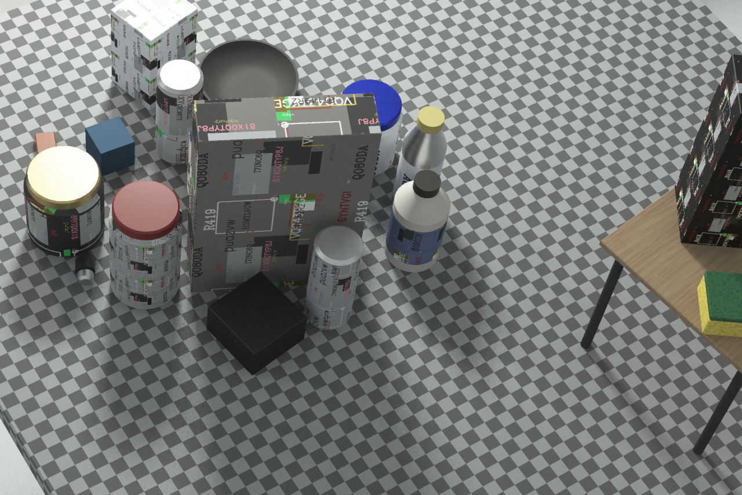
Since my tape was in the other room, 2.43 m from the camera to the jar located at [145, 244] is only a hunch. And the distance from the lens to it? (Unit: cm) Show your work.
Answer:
Physical size ≈ 7.5 cm
Edge pixels: (109, 244), (181, 244)
Size in pixels = 181 − 109 = 72 px
Focal length ≈ 1650 px
Depth = focal length × physical size ÷ size in pixels = 1650 × 7.5 ÷ 72 = 171.9 cm
